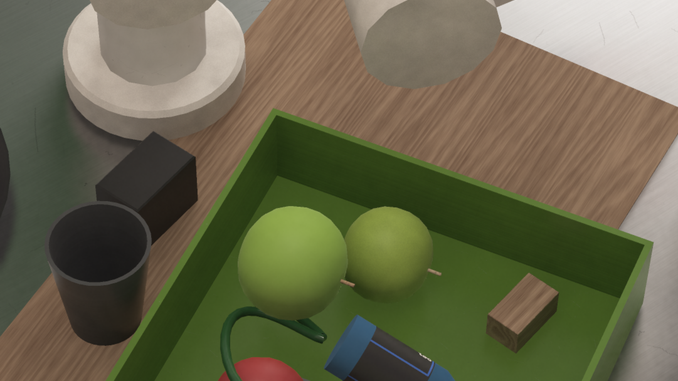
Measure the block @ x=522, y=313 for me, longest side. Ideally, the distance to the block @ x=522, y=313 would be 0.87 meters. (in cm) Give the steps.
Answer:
Distance from the camera ≈ 181.0 cm
Endpoints: (495, 340), (548, 285)
Size in the image = √((548 − 495)² + (340 − 285)²) = 76 px
Focal length ≈ 2500 px
True size = distance from the camera × size in the image ÷ focal length = 181.0 × 76 ÷ 2500 = 5.5 cm
